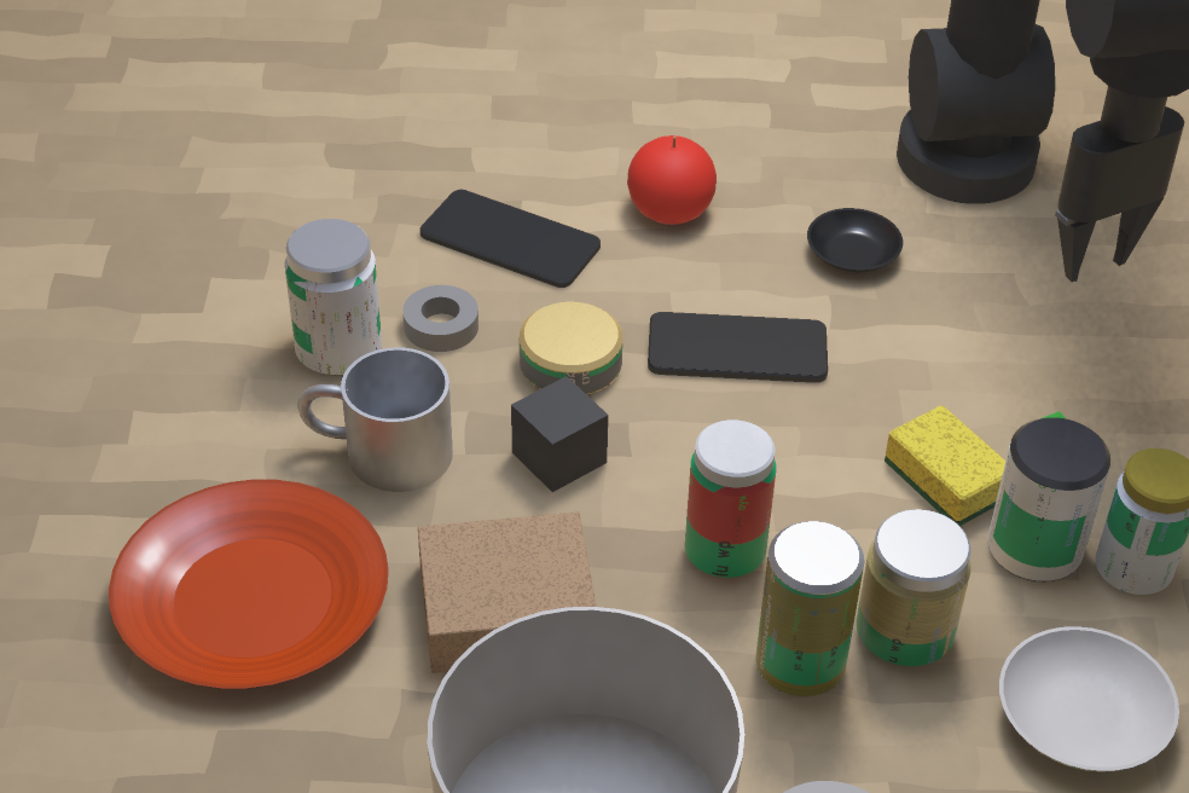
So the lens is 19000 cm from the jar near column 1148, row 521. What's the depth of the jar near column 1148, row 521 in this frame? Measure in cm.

About 144 cm, going by the photo. Is 19000 cm a typo?

